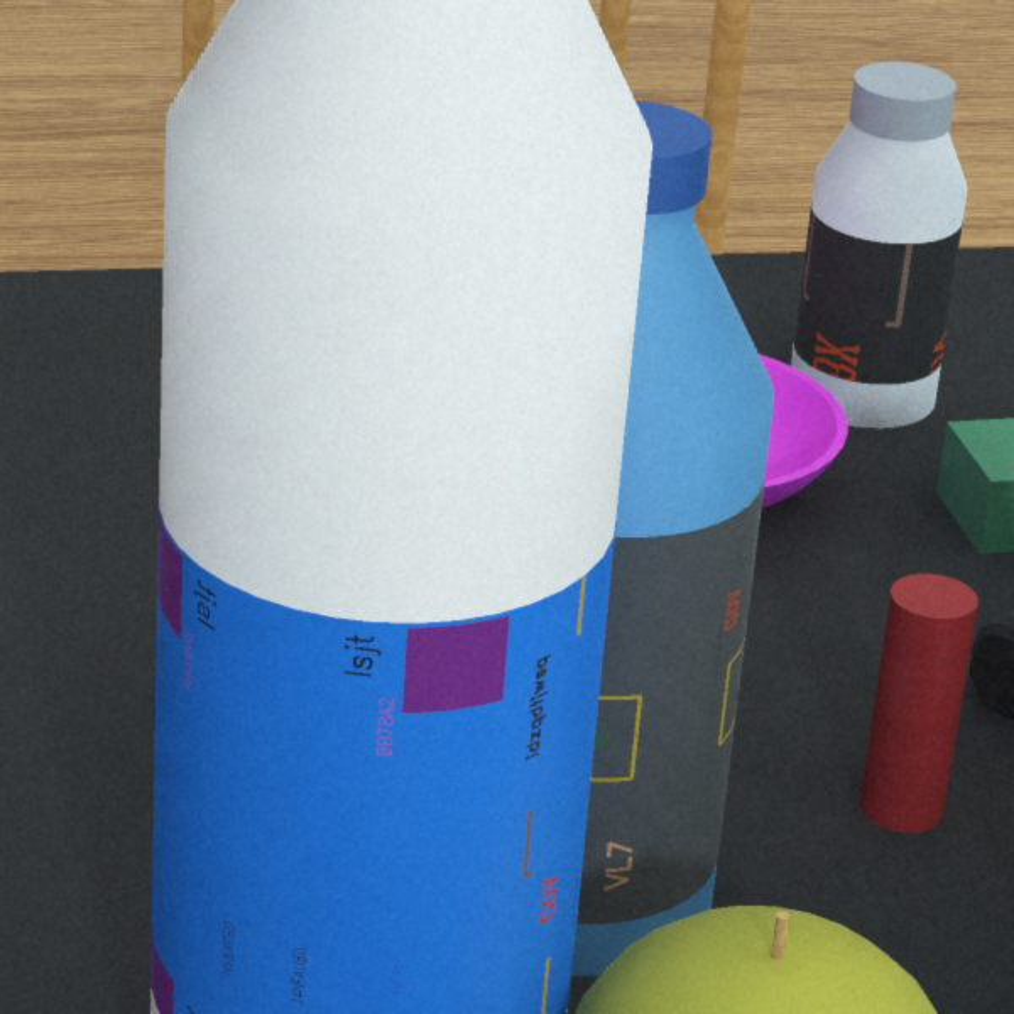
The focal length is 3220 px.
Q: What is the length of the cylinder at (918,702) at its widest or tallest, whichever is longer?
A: It's about 0.066 meters long.
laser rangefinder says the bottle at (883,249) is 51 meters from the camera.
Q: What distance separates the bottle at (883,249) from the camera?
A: It looks closer to 0.957 meters, so I'd double-check that 51 meters.
